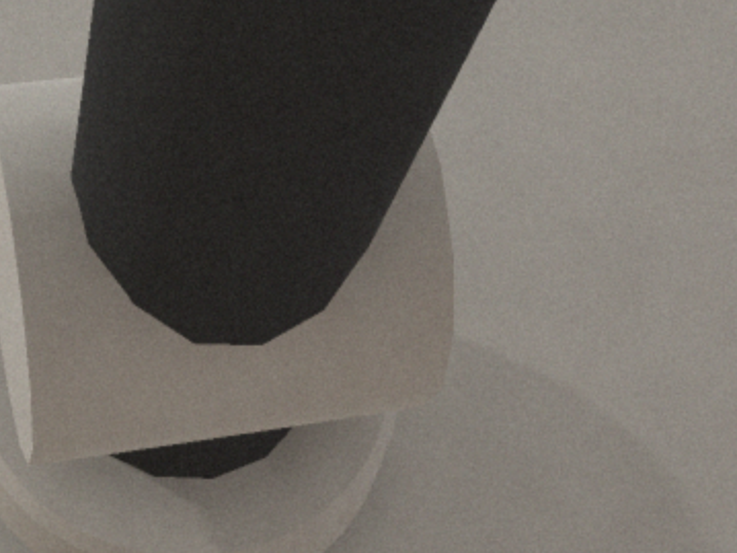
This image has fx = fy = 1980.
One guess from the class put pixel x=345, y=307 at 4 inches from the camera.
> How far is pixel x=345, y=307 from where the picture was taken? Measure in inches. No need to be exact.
21 inches.
